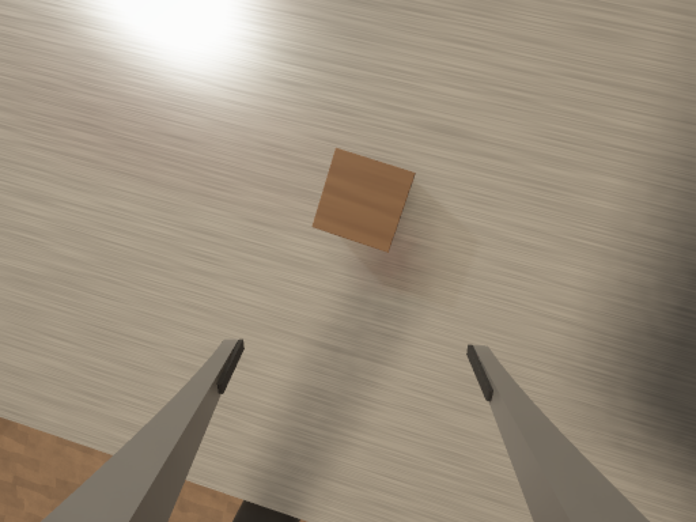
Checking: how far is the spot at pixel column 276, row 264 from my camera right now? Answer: 28.7 centimeters
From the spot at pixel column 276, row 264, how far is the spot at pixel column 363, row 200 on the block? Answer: 9.8 centimeters
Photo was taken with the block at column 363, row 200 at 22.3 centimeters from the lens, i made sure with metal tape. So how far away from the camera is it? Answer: 22.3 centimeters
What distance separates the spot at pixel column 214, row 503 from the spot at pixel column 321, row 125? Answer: 155.3 centimeters
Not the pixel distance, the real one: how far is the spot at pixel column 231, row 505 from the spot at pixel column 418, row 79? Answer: 157.2 centimeters
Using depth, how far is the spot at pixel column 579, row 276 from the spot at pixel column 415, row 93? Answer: 16.9 centimeters
